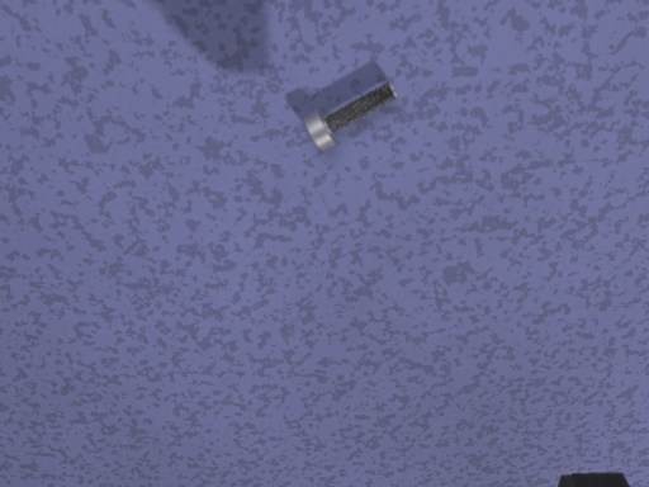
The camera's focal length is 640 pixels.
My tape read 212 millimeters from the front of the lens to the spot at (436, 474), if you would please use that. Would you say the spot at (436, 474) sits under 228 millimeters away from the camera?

Yes

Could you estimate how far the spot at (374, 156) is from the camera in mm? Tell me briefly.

The camera is 141 millimeters from the spot at (374, 156).

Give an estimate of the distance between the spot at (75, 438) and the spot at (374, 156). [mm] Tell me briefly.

I get 127 millimeters.

